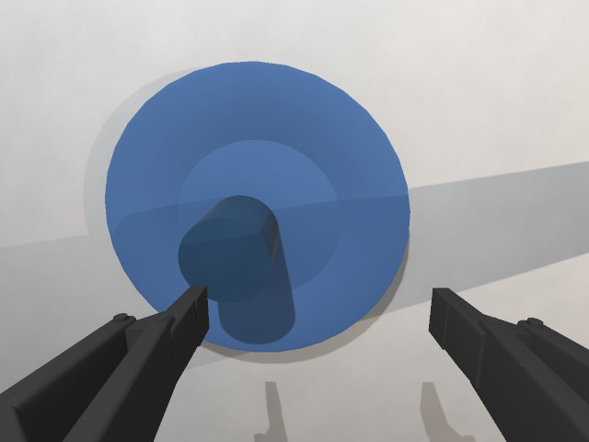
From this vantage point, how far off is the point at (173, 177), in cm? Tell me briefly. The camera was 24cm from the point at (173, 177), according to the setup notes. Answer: According to the information above, 24cm.
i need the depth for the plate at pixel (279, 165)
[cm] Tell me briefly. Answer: Depth: 23.7cm.
